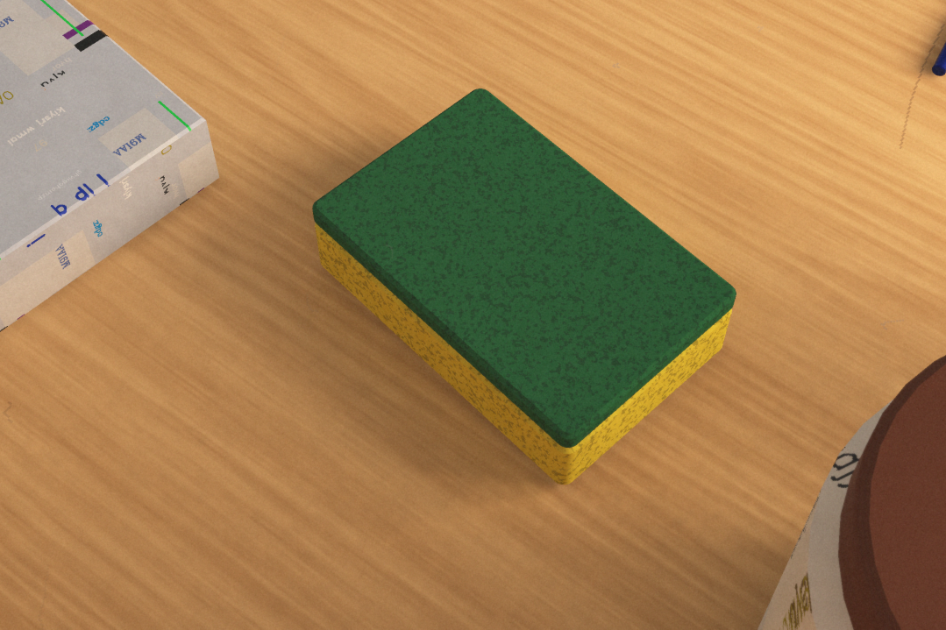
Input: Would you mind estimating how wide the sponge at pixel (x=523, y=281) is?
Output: Approximately 62 millimeters.
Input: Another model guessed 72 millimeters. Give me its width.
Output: Approximately 62 millimeters.
